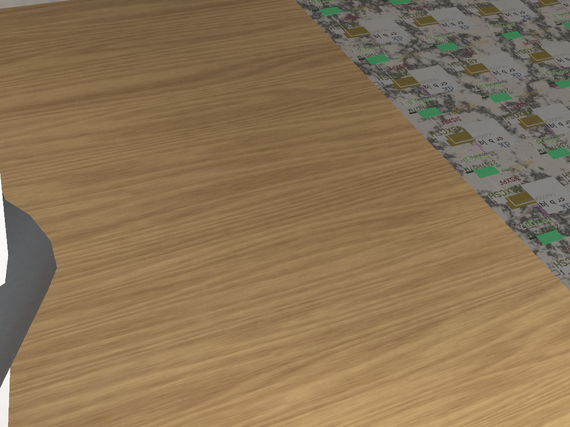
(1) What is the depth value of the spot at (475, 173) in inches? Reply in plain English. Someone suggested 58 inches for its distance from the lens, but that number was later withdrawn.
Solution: It's 85 inches away.
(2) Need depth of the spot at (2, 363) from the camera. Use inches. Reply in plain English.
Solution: I'd estimate 15.7 inches.
